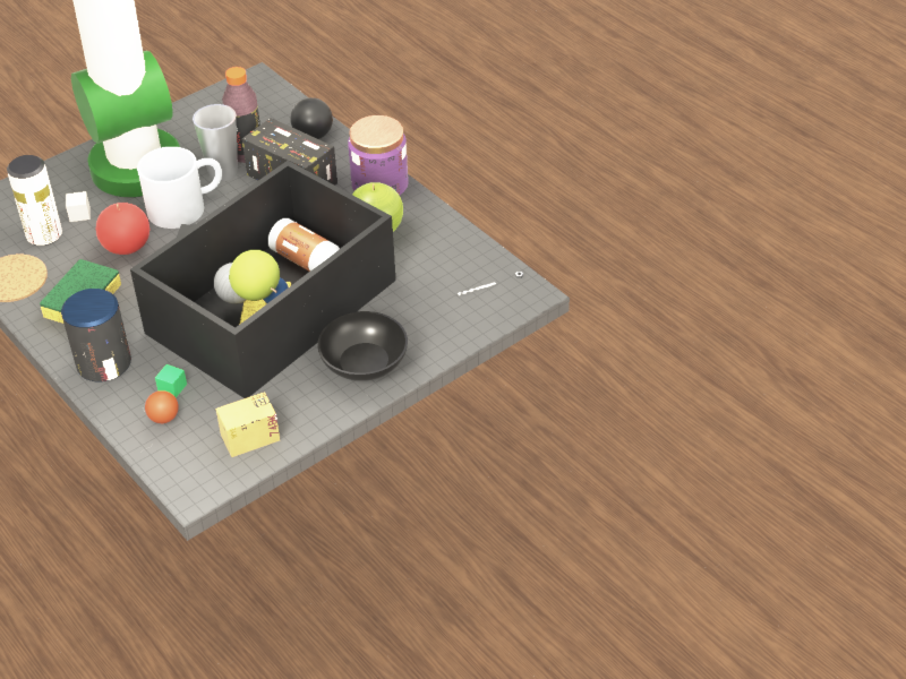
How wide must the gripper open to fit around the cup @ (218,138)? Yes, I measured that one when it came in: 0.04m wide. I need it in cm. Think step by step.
Actual size = 4.0 cm, as given
Answer: 4.0 cm
